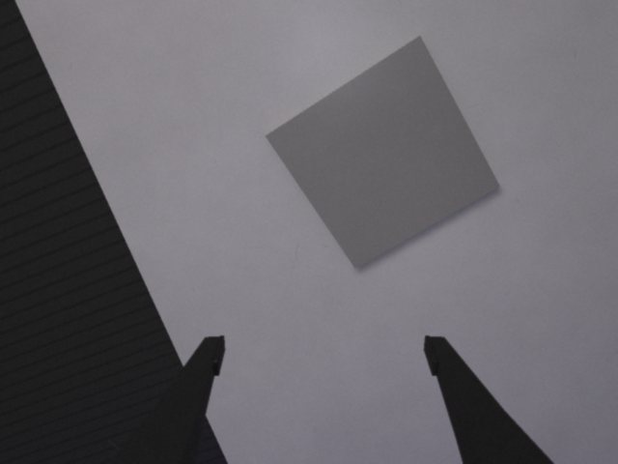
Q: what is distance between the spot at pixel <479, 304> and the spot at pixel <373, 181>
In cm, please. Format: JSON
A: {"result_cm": 9.7}
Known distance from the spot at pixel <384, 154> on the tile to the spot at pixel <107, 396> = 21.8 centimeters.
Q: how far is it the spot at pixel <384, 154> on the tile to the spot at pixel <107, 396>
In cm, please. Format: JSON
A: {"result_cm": 21.8}
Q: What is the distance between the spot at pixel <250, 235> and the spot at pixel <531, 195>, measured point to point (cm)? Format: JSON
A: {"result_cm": 14.8}
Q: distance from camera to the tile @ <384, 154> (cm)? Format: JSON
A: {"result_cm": 27.7}
